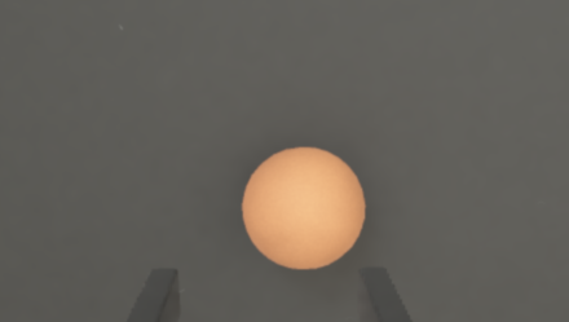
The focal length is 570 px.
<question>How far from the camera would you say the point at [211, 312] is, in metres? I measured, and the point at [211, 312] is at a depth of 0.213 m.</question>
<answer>0.213</answer>
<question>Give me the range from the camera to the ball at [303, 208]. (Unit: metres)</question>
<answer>0.151</answer>
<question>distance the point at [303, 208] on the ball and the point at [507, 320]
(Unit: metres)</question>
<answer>0.082</answer>
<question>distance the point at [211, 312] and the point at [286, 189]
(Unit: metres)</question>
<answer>0.083</answer>
